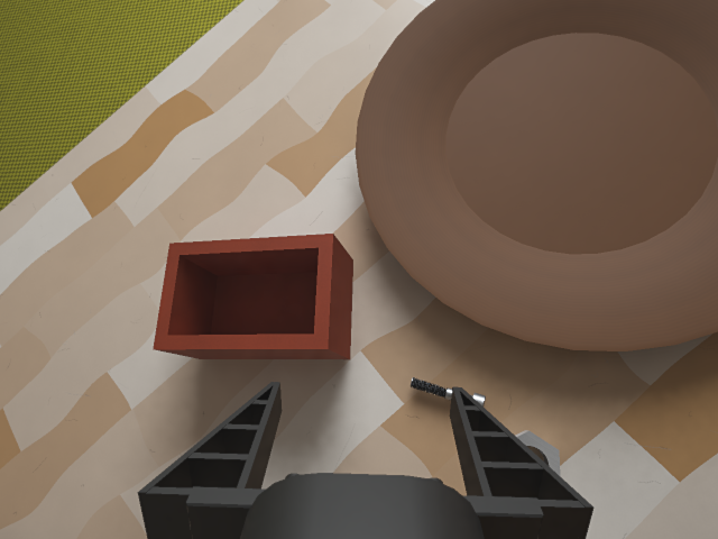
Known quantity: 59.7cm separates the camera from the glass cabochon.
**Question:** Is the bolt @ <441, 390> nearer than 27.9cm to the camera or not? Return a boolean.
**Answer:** True

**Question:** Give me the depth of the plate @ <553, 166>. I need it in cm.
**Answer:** 26.3

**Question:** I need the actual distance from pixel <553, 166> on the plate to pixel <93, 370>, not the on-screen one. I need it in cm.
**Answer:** 30.8

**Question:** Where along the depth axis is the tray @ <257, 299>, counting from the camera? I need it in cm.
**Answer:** 28.1

